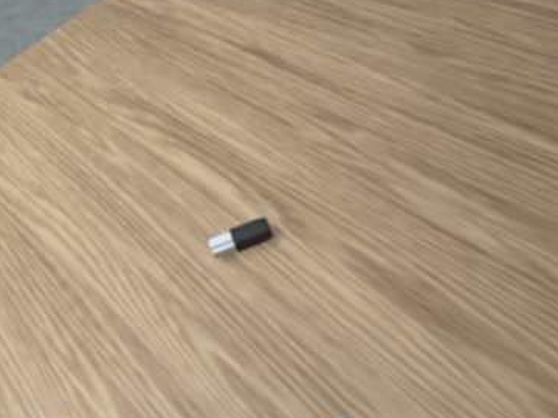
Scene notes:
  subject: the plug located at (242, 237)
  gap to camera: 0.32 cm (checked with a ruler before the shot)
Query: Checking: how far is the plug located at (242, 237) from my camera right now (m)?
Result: Roughly 0.32 m. The 0.32 cm figure must have the wrong number or unit.
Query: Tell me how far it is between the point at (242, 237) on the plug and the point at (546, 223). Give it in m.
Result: 0.177 m.
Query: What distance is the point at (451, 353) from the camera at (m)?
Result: 0.272 m.
